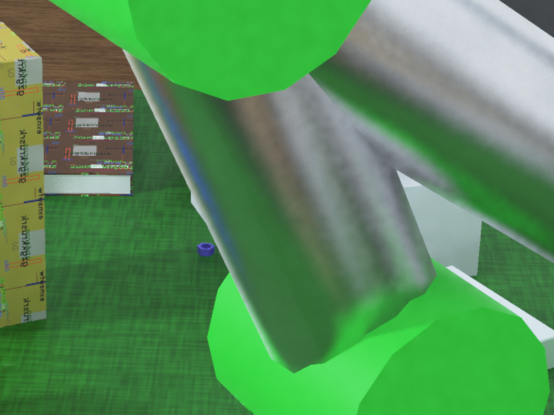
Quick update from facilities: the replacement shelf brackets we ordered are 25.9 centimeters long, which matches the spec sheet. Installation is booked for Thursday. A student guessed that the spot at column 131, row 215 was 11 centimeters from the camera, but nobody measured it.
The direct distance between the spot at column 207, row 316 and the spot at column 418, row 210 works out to 14.5 centimeters.
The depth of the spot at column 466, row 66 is 72.4 centimeters.
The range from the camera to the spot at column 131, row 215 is 122.2 centimeters.
